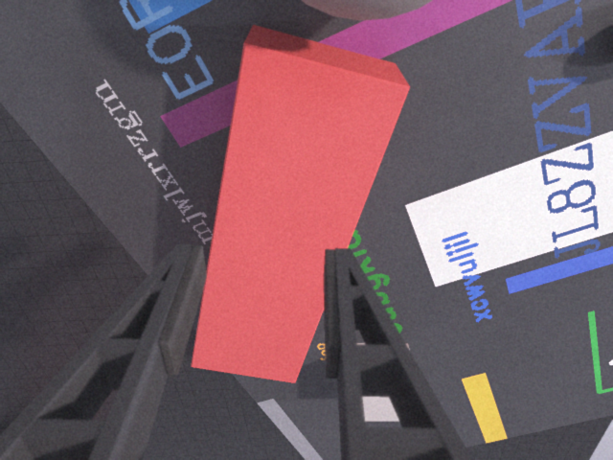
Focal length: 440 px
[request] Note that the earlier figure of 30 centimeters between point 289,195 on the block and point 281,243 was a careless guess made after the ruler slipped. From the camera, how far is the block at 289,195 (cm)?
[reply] Approximately 16.7 centimeters.
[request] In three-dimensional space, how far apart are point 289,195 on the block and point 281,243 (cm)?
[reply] Approximately 2.3 centimeters.
